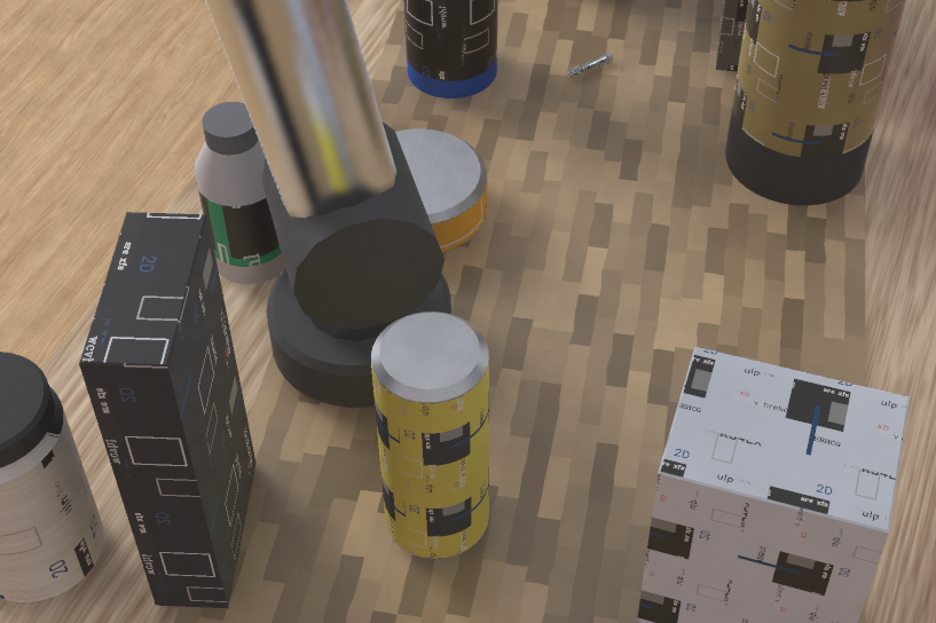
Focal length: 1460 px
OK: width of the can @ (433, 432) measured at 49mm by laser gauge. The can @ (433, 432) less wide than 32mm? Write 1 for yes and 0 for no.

0

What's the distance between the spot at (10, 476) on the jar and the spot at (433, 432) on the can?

About 181mm.

